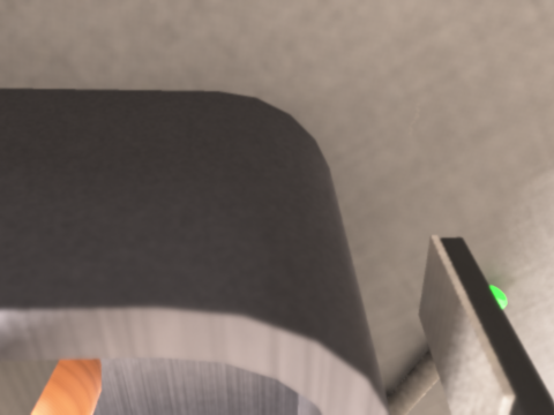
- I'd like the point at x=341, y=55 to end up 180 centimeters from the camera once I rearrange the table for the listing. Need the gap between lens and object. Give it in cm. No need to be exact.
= 11
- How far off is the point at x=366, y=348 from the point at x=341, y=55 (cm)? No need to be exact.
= 7
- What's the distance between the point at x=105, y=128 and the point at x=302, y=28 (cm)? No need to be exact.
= 5
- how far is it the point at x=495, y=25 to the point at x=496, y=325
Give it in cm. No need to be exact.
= 7
